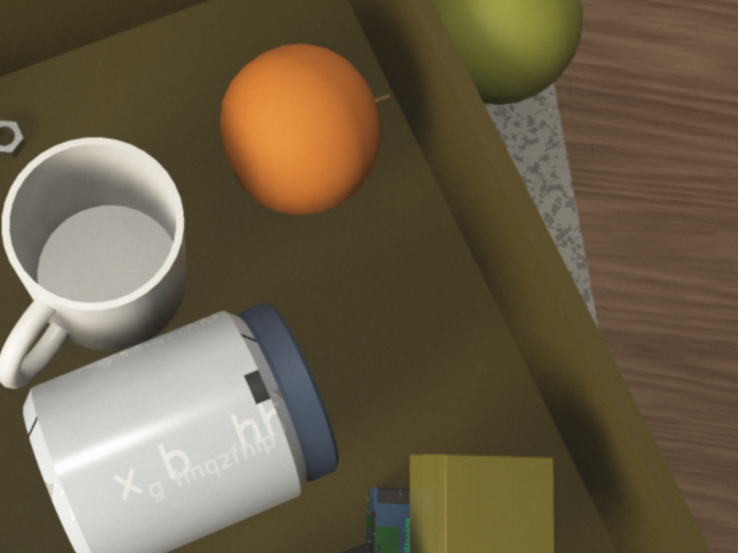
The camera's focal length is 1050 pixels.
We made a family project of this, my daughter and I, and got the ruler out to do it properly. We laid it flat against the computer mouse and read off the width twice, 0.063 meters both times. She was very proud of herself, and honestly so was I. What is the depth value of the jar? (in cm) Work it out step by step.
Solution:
Actual size ≈ 11.2 cm
Opposite edges: (49, 490), (316, 382)
Apparent size = sqrt((316 - 49)^2 + (490 - 382)^2) = 288 px
Depth = focal length * actual size / apparent size = 1050 * 11.2 / 288 = 40.8 cm
